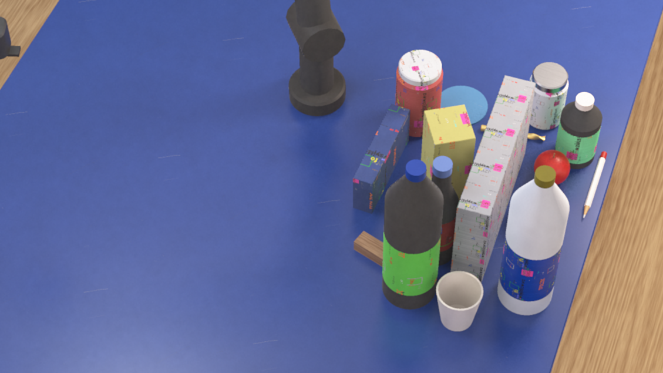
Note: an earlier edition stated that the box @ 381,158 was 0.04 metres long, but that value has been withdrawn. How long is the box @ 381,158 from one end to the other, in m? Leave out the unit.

0.19

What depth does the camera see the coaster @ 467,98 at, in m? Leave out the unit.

2.57

